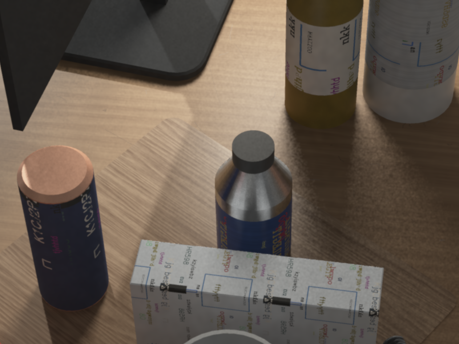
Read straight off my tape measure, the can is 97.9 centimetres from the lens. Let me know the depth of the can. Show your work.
Distance from the camera = 97.9 cm, as given
No estimate is needed, so the answer is 97.9 cm.
